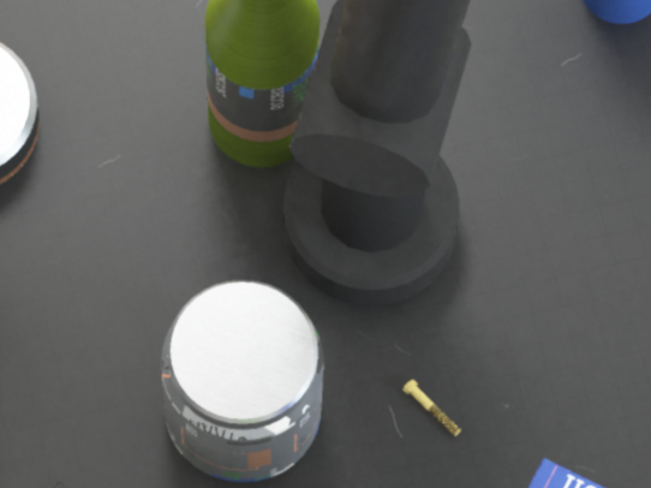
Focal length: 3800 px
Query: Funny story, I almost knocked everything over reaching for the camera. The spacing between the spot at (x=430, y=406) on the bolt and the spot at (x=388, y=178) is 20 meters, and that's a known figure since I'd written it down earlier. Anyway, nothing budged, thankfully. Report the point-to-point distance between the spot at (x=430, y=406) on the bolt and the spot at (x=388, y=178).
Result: 20 meters can't be right. It looks like about 0.2 meters.
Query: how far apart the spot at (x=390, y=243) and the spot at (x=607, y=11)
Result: 0.2 meters
